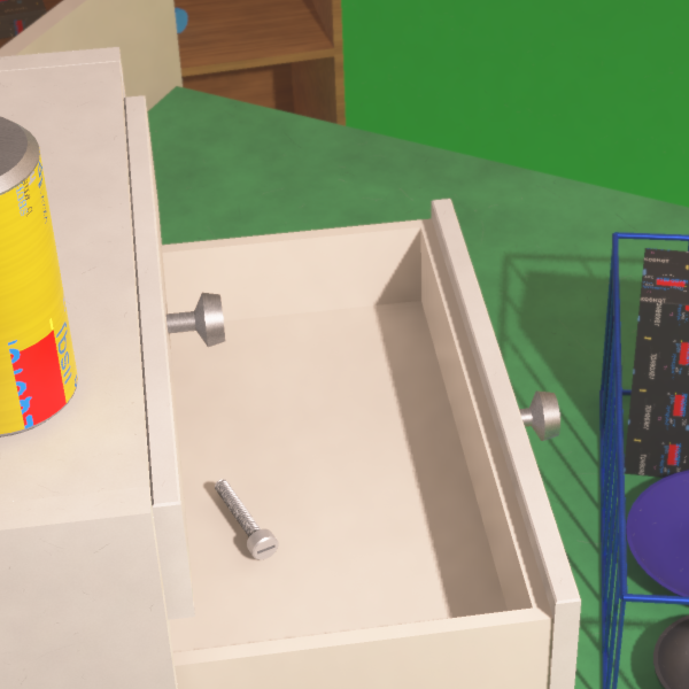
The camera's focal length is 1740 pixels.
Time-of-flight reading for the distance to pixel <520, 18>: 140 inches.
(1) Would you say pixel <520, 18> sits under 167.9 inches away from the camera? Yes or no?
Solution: yes
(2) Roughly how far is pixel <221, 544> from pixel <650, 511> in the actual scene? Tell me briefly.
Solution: 21.3 inches
